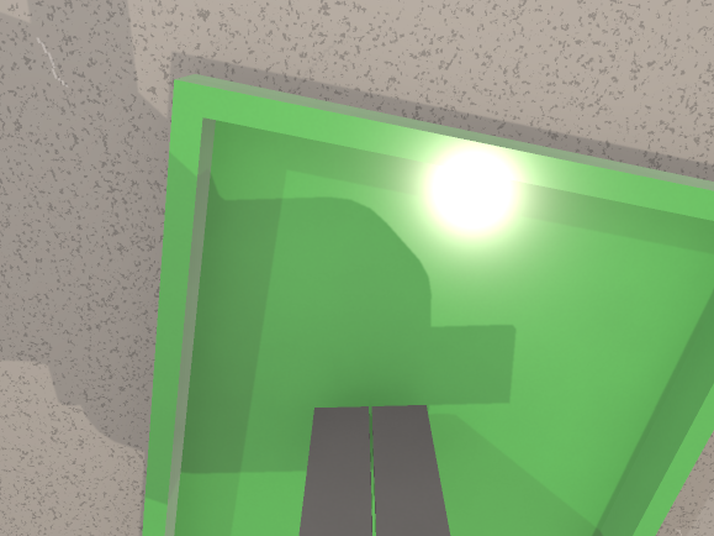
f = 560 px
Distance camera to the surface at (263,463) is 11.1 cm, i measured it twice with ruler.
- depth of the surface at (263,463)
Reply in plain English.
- 11.1 cm.
